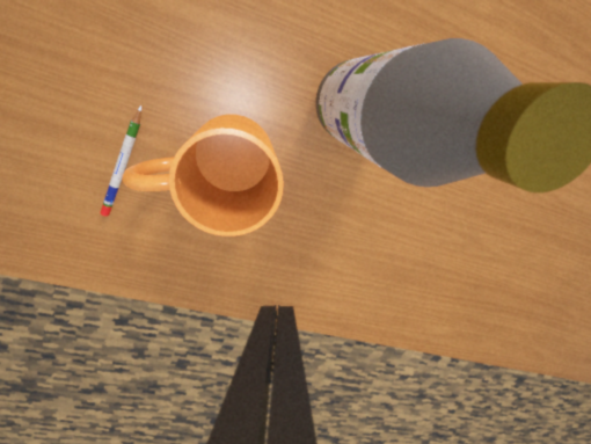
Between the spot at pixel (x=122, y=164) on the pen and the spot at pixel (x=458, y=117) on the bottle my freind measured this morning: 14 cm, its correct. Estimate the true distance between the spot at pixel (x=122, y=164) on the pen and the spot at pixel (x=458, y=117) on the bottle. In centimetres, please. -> 14 cm
